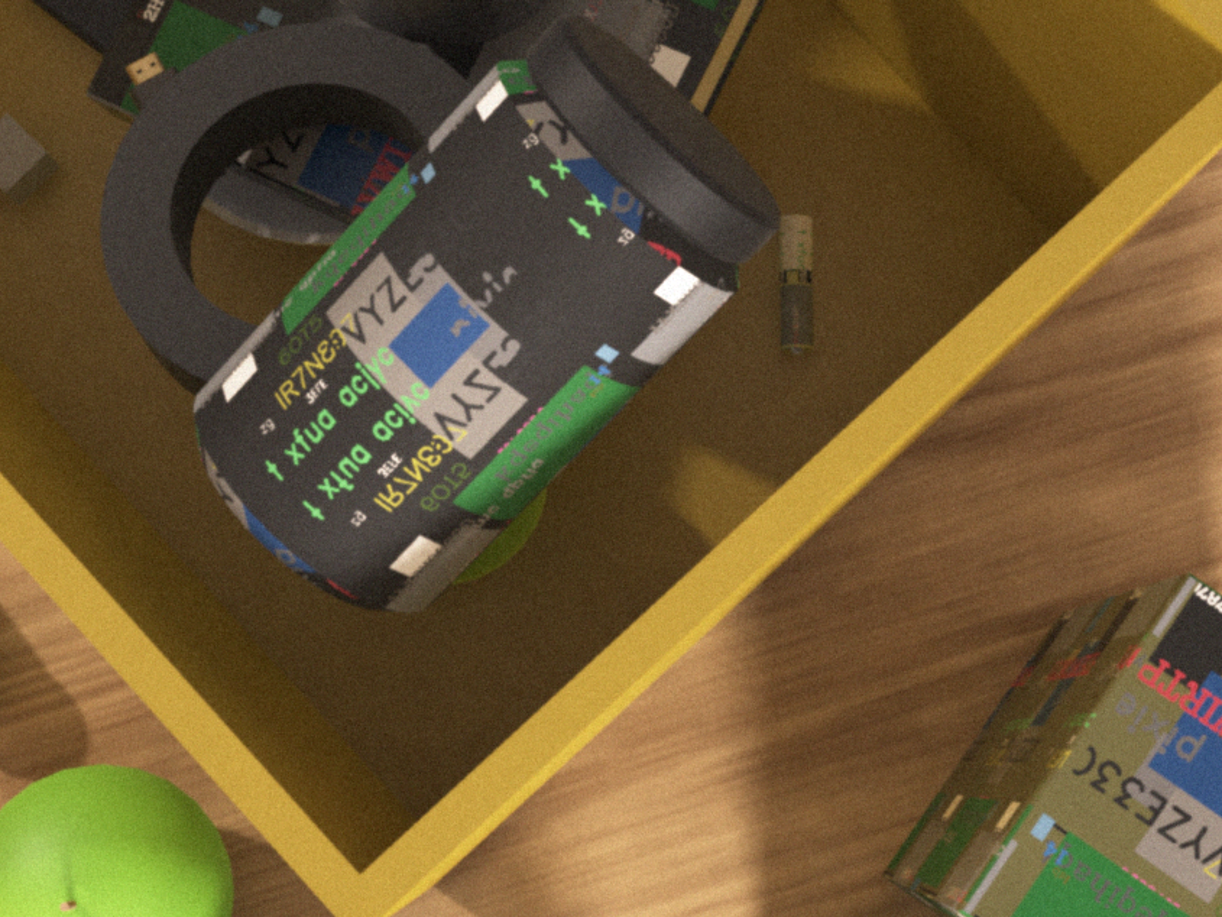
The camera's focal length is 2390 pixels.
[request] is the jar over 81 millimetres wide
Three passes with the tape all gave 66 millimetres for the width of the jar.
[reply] Nope.
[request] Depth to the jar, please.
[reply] 469 millimetres.
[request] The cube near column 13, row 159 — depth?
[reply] 651 millimetres.
